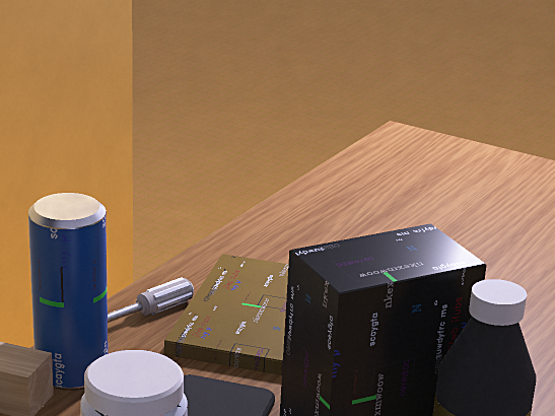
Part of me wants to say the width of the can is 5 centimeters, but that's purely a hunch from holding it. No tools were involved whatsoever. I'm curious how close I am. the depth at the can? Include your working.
True size: about 5.2 cm
Edges: (31, 292), (106, 291)
Apparent size = sqrt((106 - 31)^2 + (292 - 291)^2) = 75 px
Focal length: about 1420 px
Depth = focal length * true size / apparent size = 1420 * 5.2 / 75 = 98.5 cm
